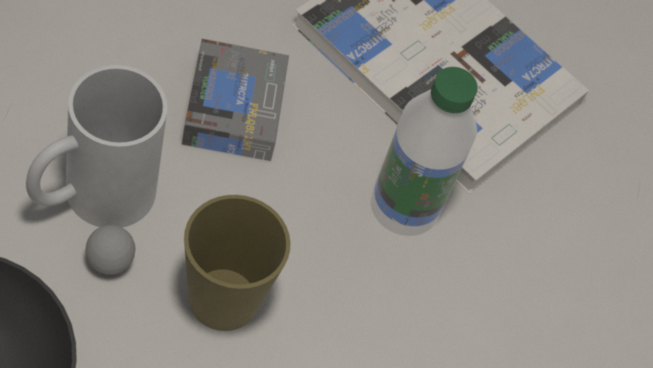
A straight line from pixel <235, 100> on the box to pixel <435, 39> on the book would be 7.2 inches long.
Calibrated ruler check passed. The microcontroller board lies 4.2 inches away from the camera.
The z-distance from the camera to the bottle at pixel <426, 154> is 39.1 inches.
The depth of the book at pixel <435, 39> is 45.8 inches.
